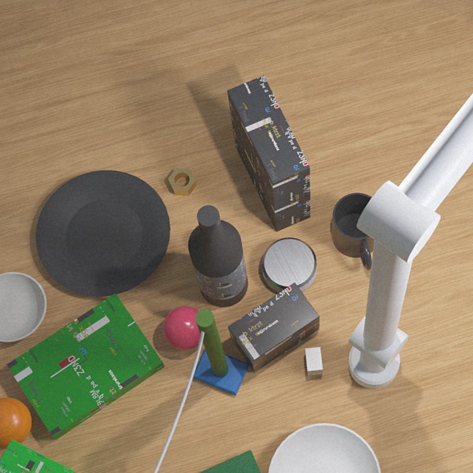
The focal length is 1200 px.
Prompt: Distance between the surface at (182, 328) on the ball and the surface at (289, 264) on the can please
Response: 20 cm

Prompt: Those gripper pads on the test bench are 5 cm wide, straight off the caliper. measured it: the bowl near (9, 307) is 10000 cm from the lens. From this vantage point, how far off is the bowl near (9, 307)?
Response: About 185 cm, going by the photo. Is 10000 cm a typo?

